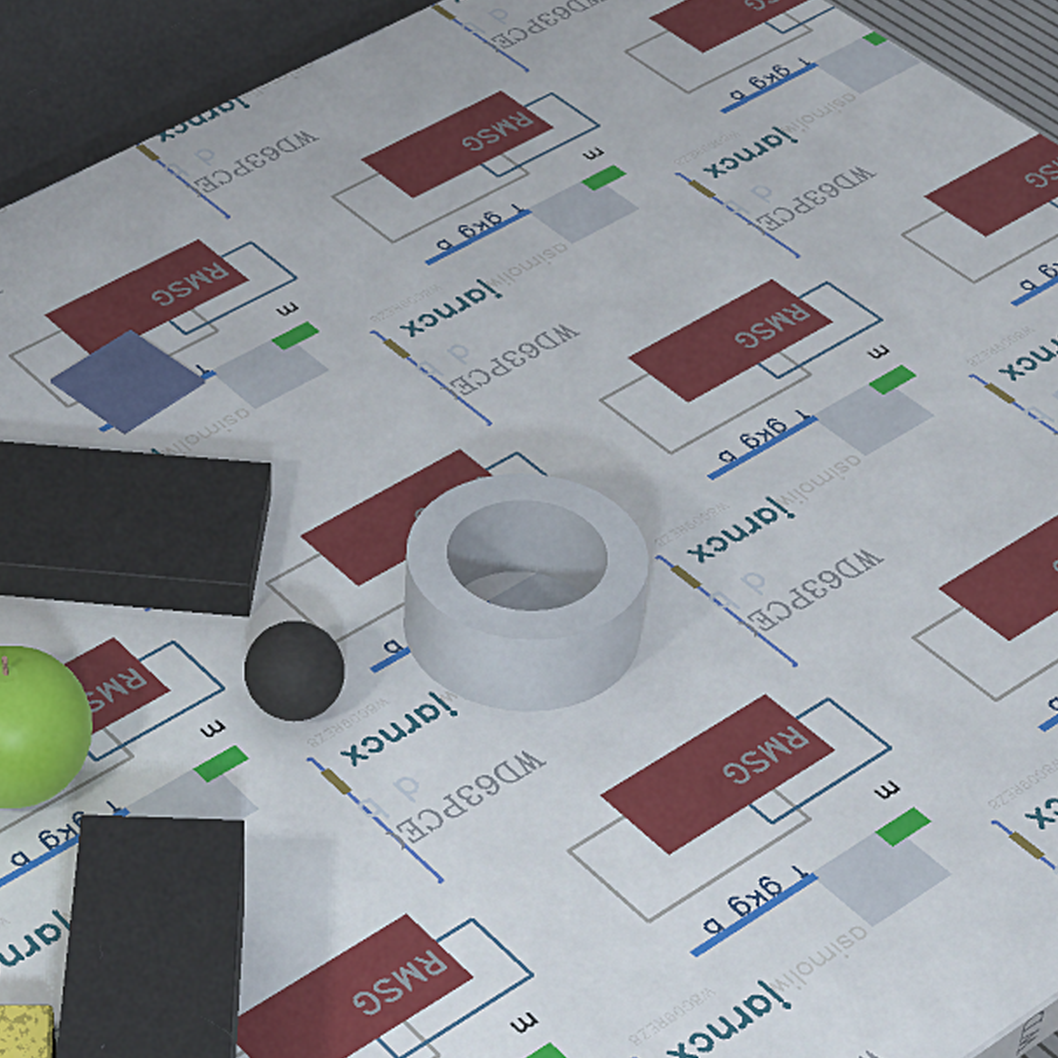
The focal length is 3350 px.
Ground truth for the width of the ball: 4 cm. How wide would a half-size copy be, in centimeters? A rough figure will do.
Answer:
2 cm
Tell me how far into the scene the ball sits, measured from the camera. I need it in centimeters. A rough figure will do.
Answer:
134 cm
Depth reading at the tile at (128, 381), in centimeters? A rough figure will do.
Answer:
153 cm
